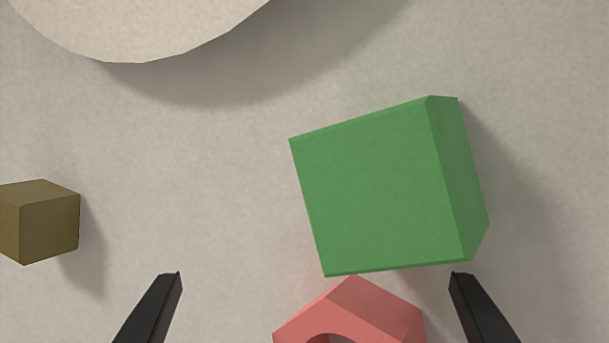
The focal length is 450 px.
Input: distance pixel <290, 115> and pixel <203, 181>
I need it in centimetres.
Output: 4.3
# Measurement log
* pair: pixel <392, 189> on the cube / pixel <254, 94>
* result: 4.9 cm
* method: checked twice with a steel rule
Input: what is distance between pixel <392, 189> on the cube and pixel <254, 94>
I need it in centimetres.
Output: 4.9
